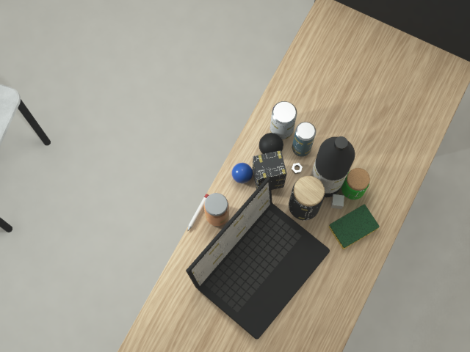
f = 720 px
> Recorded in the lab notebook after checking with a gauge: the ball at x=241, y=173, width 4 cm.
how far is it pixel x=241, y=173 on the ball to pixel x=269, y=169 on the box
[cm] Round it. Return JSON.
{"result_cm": 8}
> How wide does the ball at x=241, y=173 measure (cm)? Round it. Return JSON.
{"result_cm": 4}
